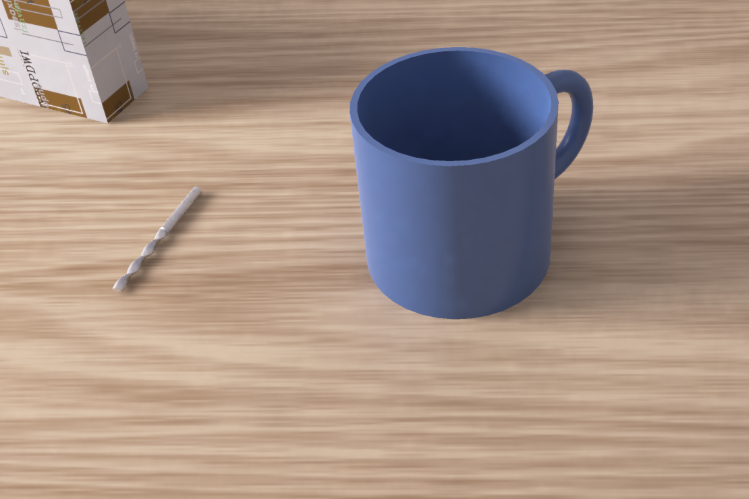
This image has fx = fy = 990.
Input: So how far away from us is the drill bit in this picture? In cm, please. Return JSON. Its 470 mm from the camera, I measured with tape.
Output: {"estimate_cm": 47}
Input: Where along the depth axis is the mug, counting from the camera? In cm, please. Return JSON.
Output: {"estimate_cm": 38.6}
